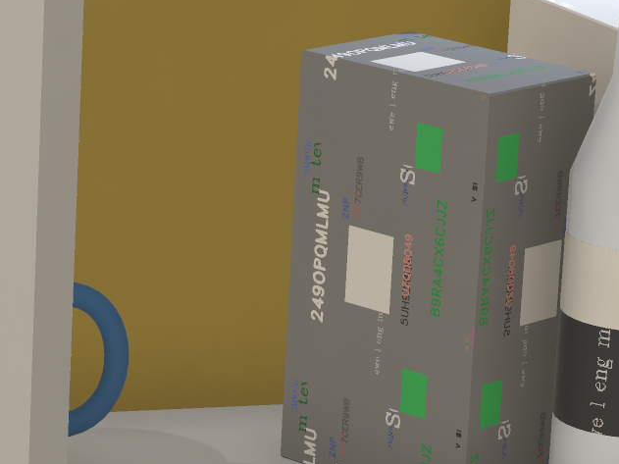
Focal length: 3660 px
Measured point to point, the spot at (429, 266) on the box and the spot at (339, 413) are 0.08 m apart.
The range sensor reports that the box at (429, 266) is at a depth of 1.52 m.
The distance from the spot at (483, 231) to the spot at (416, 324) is 0.06 m.
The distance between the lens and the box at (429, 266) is 1.52 m.
